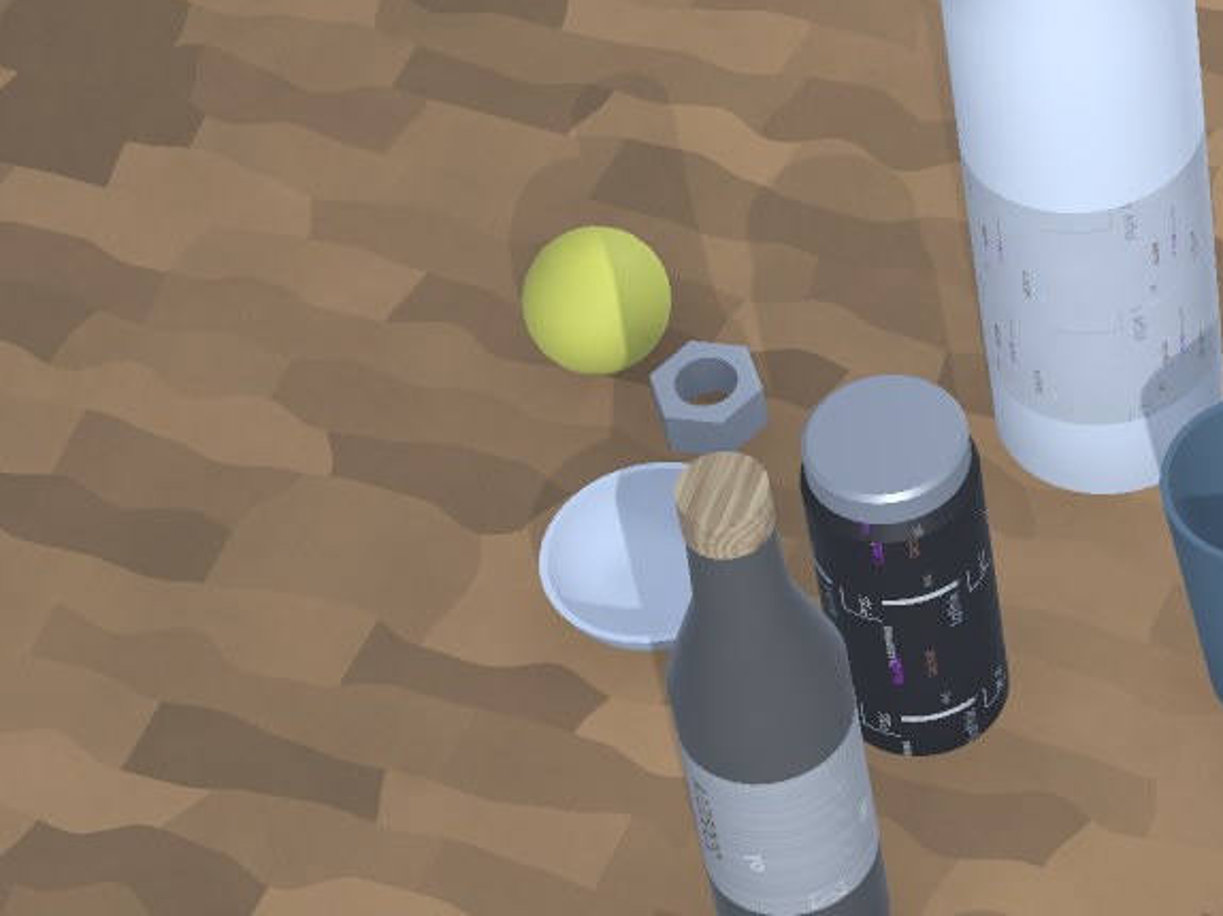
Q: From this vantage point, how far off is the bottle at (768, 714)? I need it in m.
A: 1.56 meters.
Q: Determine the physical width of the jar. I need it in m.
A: 0.06 meters.
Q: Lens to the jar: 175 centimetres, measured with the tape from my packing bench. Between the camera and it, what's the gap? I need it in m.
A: 1.75 meters.
